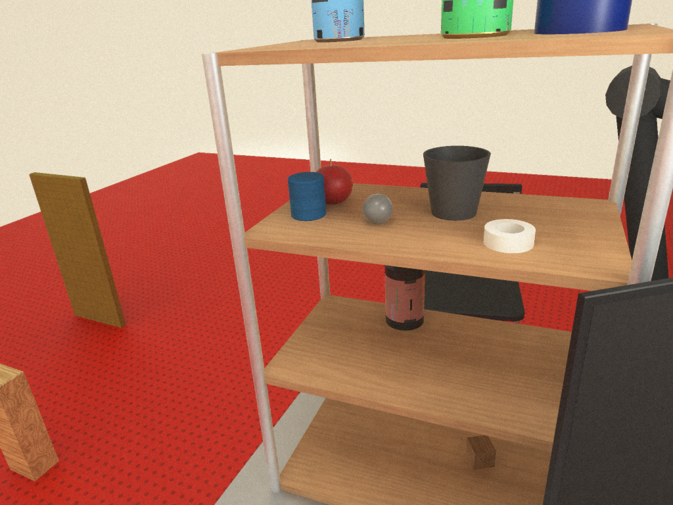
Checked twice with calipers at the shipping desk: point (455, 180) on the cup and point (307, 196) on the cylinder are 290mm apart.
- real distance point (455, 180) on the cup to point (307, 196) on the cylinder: 290mm
